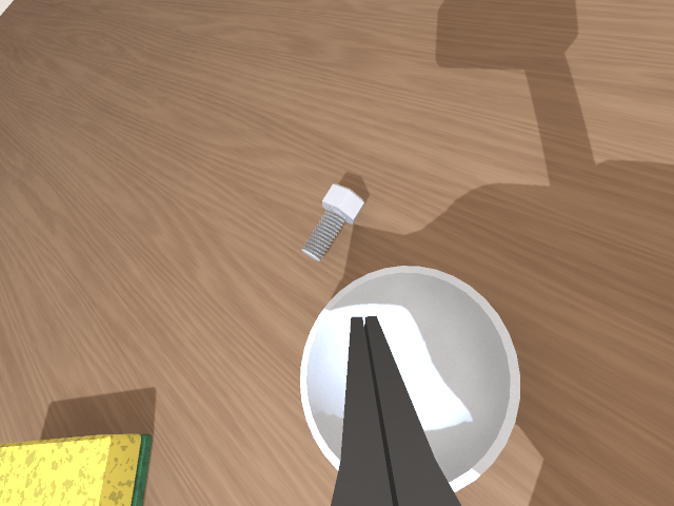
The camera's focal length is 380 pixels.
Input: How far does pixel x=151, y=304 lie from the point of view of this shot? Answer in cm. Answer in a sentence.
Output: The distance from the camera to pixel x=151, y=304 is 24.7 centimeters.
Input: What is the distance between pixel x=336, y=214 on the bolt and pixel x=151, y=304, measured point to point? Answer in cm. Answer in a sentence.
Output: The direct distance between pixel x=336, y=214 on the bolt and pixel x=151, y=304 works out to 14 centimeters.
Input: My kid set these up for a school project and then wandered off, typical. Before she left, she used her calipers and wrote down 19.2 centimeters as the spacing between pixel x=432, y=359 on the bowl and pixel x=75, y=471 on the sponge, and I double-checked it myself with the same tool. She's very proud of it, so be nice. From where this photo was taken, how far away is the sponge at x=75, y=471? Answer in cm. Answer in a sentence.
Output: Along the camera's viewing axis, the sponge at x=75, y=471 is 19.9 centimeters out.
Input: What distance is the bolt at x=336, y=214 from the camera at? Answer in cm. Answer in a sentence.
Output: The z-distance from the camera to the bolt at x=336, y=214 is 21.2 centimeters.
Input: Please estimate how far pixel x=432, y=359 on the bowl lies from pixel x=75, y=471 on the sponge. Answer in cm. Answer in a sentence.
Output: Taking depth into account, pixel x=432, y=359 on the bowl and pixel x=75, y=471 on the sponge are 19.2 centimeters apart.
